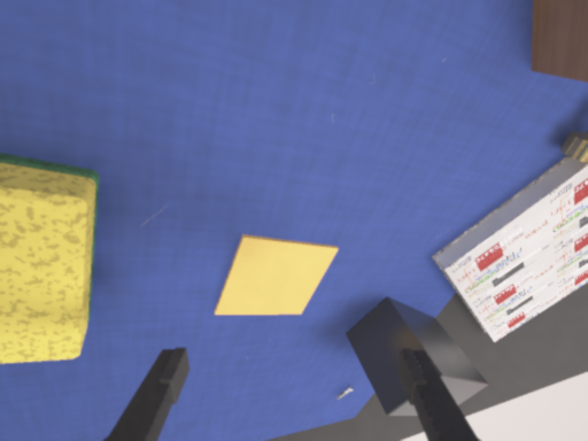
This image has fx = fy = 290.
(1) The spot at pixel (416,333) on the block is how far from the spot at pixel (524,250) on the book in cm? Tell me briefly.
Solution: About 11.1 centimeters.
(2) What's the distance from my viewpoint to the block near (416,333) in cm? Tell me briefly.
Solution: Looks like 21 centimeters.
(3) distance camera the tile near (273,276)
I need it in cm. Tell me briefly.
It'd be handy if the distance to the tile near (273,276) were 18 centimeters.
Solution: The tile near (273,276) sits about 17.5 centimeters away.
